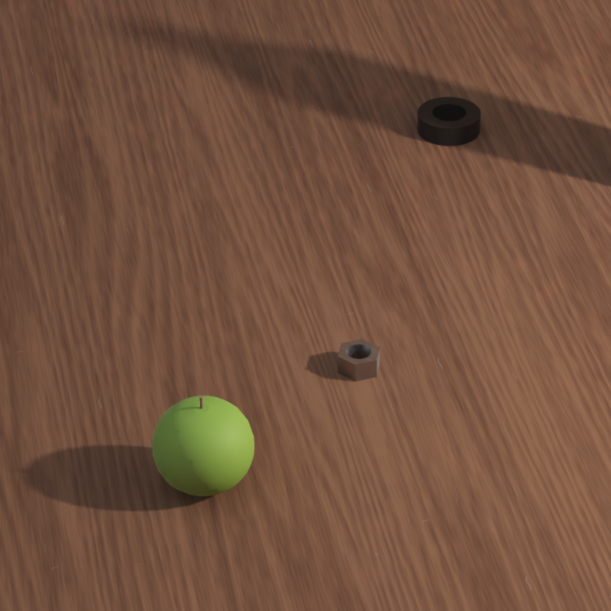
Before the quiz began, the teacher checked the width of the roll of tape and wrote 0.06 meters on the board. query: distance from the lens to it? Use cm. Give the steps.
Actual span = 6.0 cm, as given
Edges: (417, 121), (480, 121)
Span in the image = 480 - 417 = 63 px
Focal length ≈ 2520 px
Distance from the camera = focal length * actual span / span in the image = 2520 * 6.0 / 63 = 240.0 cm
